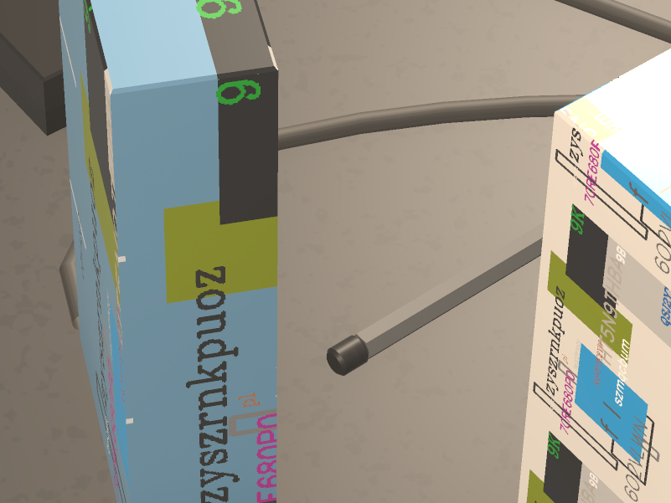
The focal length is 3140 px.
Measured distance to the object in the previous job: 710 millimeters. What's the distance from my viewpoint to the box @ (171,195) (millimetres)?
702 millimeters.
